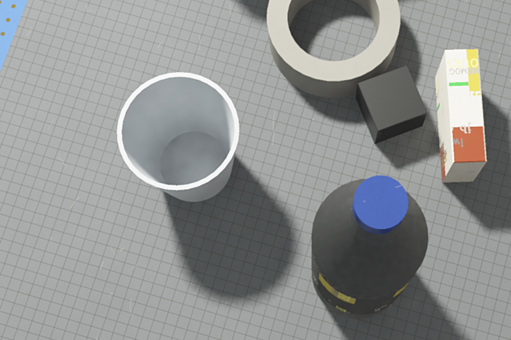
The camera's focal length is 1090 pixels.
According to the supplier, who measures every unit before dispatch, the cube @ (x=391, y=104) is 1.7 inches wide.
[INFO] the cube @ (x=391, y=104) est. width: 1.7 inches
